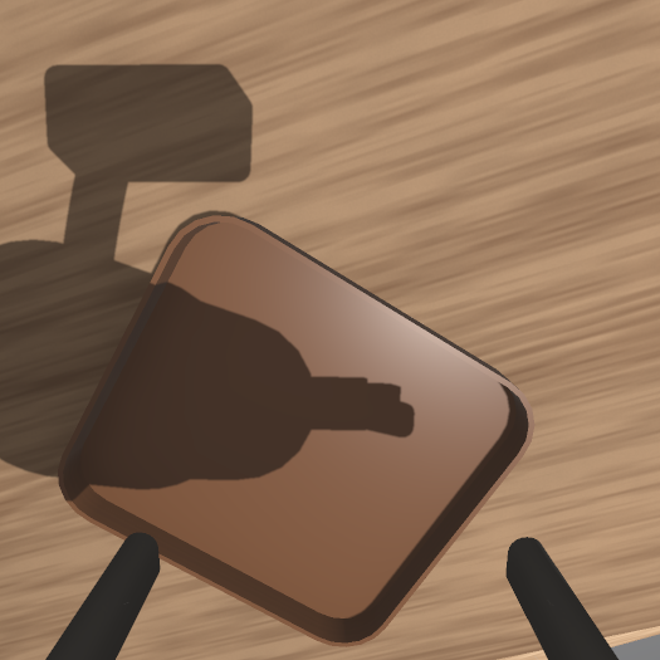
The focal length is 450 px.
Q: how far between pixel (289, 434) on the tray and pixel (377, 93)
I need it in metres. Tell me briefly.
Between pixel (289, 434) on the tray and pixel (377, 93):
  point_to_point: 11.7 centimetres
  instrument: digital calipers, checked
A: Straight line: 0.117 m.
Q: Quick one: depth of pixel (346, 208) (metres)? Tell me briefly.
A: 0.147 m from the camera.
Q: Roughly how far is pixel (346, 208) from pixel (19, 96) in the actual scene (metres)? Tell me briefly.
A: Straight line: 0.109 m.
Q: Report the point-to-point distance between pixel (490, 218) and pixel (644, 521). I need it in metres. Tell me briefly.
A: Straight line: 0.129 m.
